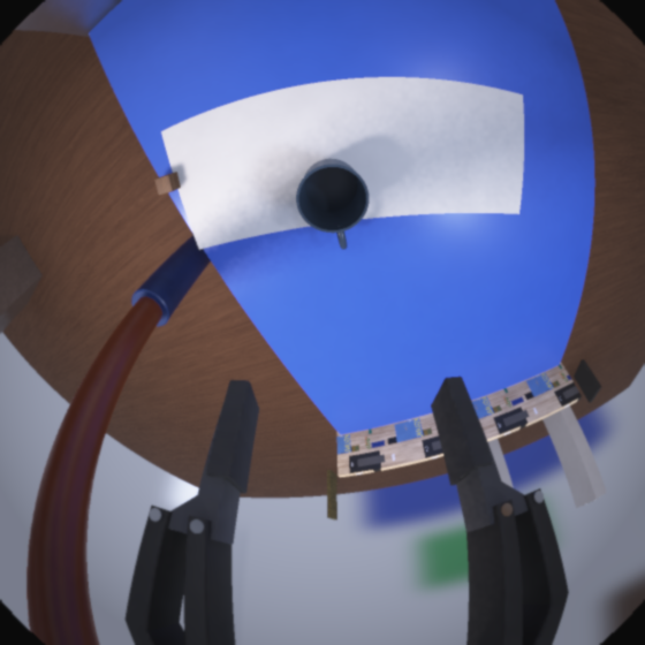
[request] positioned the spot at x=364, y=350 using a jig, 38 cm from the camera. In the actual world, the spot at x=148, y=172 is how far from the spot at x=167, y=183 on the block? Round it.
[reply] around 74 cm
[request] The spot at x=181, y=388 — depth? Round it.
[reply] around 143 cm
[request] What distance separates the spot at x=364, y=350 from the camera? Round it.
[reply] 38 cm
